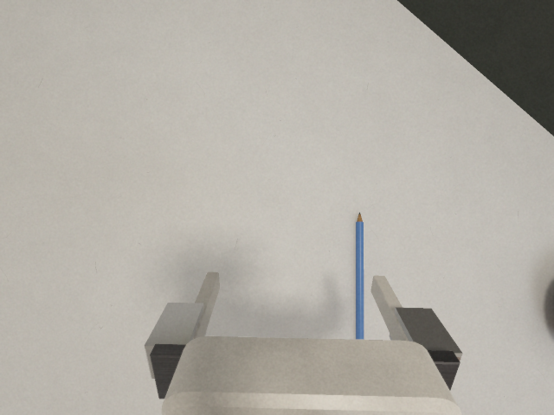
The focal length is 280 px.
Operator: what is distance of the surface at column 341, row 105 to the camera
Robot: The camera is 29.9 cm from the surface at column 341, row 105.
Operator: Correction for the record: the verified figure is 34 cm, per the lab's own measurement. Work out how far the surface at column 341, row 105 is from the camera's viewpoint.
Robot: Depth: 34 cm.
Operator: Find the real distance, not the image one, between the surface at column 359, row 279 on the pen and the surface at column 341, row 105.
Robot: Straight line: 20.3 cm.
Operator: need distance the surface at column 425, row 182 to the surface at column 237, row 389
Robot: Straight line: 32.9 cm.
